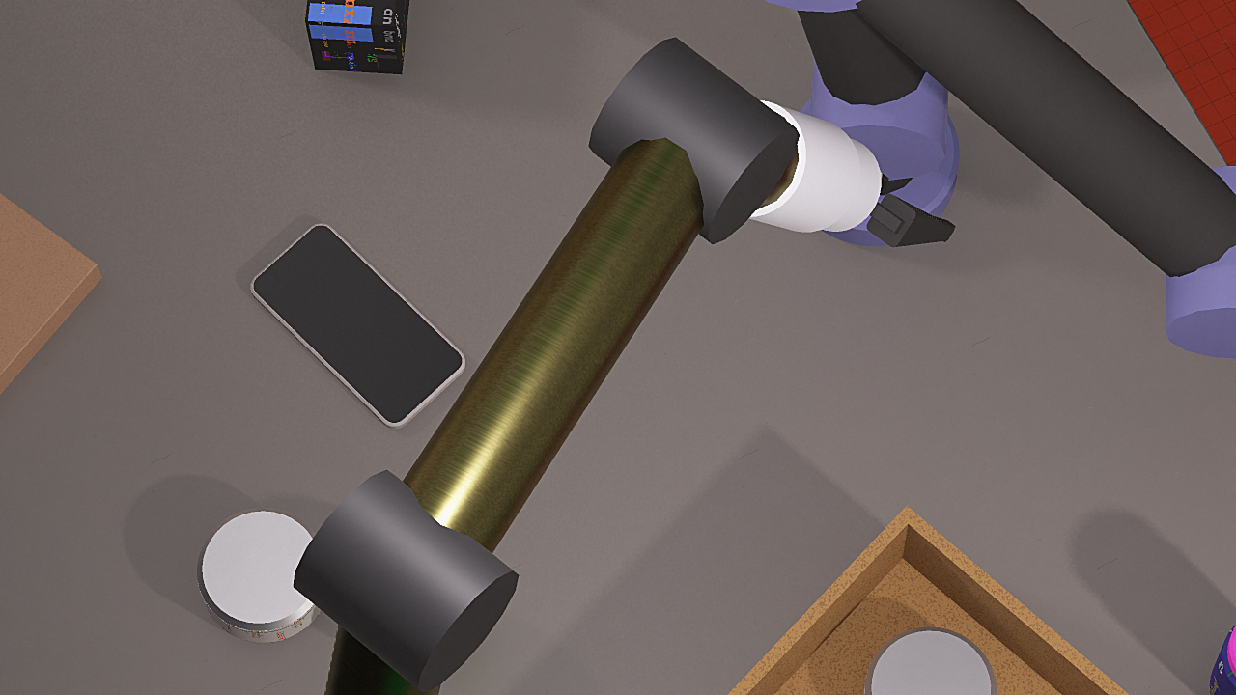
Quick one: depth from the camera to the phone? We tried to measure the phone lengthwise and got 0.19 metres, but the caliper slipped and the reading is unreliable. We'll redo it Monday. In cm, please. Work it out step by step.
True size ≈ 14.8 cm
Edge pixels: (282, 252), (433, 398)
Size in the image = √((433 - 282)² + (398 - 252)²) = 210 px
Focal length ≈ 4130 px
Depth = focal length × true size / size in the image = 4130 × 14.8 / 210 = 291.1 cm
